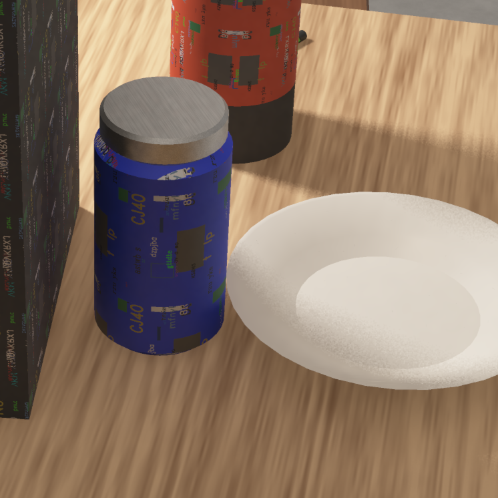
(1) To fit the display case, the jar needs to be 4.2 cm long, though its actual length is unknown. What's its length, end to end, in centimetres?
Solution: Approximately 14.1 cm.
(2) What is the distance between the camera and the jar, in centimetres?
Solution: Approximately 82.7 cm.
